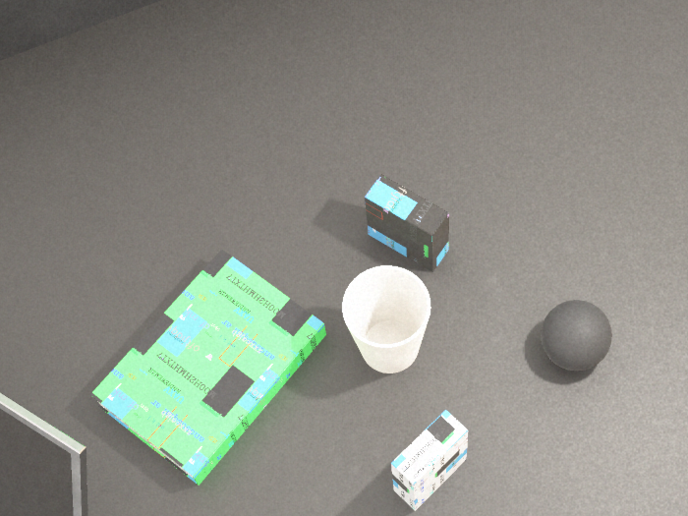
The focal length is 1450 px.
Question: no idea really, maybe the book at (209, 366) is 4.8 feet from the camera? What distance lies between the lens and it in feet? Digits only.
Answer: 4.5

